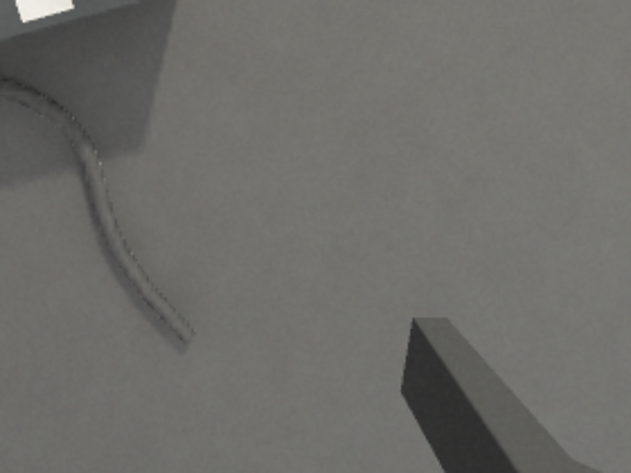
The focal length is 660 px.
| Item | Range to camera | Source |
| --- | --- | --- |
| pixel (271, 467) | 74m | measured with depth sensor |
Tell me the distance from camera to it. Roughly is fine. I think there's been a mix-up: it looks like 0.31m, not 74m.
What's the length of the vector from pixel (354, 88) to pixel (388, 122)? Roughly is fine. 0.02m
